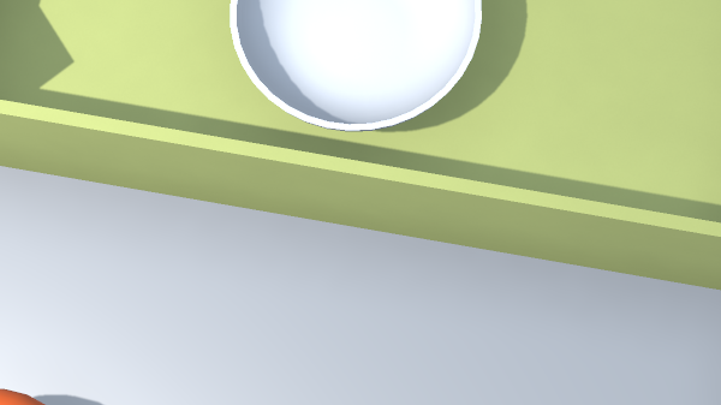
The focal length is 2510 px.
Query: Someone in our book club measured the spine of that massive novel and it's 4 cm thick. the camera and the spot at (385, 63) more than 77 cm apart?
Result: Yes.
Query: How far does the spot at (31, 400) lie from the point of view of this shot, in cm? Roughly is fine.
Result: 106 cm.
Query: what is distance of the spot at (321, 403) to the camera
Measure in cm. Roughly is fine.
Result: 111 cm.
